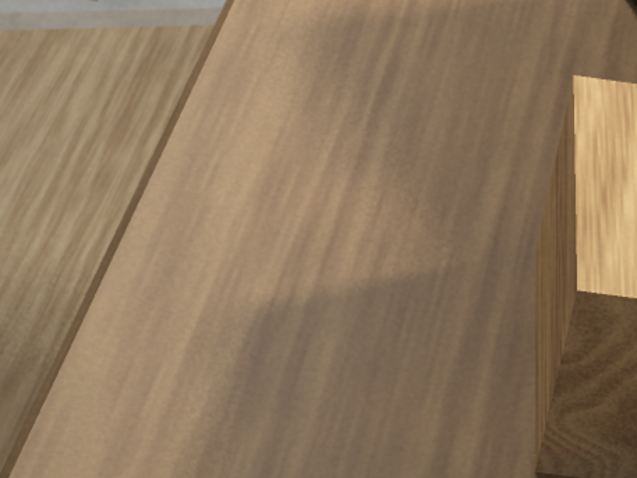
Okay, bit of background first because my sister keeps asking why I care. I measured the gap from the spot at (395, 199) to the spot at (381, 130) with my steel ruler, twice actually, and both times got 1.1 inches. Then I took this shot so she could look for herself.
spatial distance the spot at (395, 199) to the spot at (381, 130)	1.1 inches
